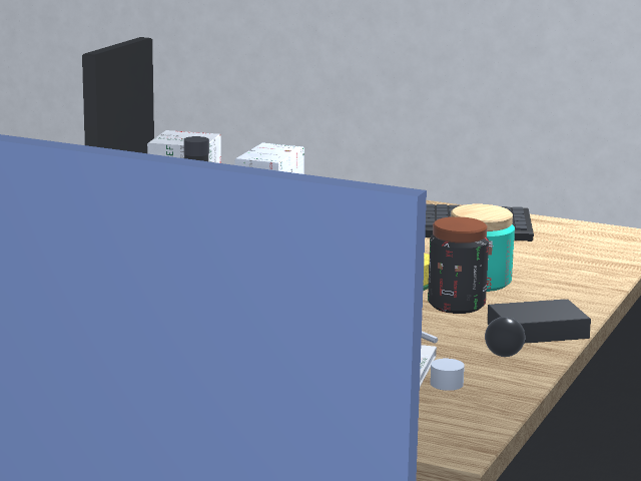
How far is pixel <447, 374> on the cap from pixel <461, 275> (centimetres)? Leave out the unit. 25
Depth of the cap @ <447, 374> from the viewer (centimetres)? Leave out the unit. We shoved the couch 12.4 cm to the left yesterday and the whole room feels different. 170
